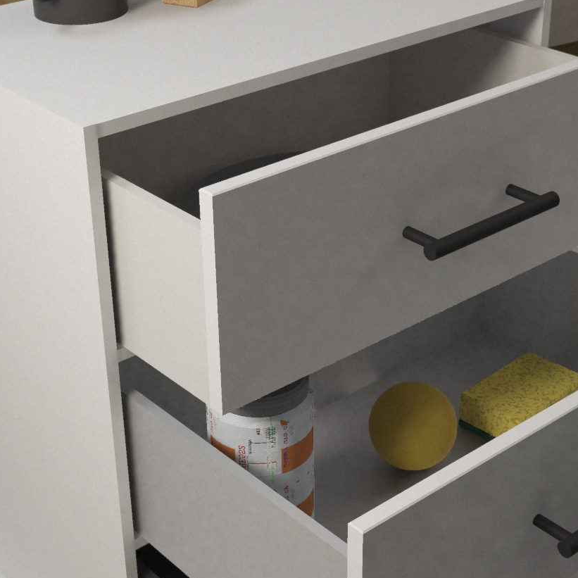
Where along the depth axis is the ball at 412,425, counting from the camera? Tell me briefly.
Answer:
About 92.5 centimetres from the camera.
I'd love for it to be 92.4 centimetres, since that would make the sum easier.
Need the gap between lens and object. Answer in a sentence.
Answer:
I'd say 92.5 centimetres.
